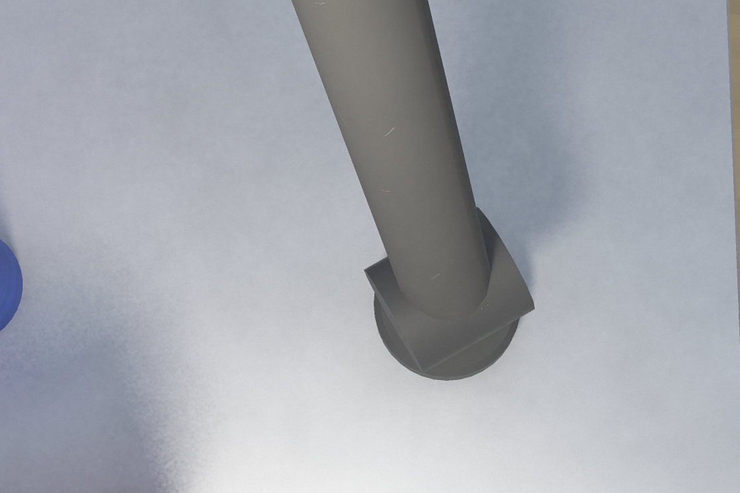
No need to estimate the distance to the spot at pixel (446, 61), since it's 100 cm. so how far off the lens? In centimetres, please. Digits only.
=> 100
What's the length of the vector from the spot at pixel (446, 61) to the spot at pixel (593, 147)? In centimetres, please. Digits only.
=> 8.2
